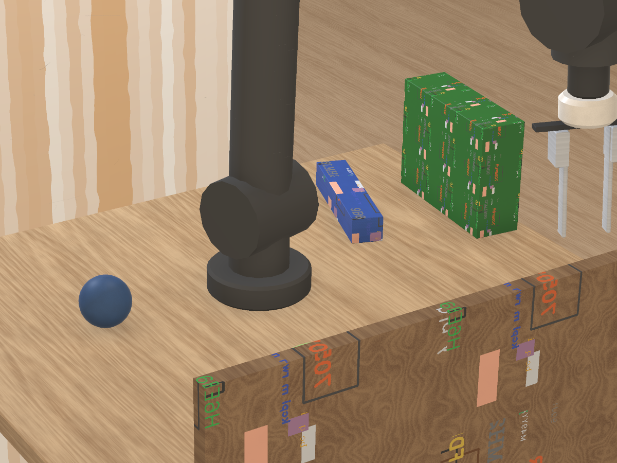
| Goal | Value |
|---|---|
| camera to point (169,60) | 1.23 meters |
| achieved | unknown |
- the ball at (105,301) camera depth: 2.2 meters
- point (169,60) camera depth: 2.91 meters
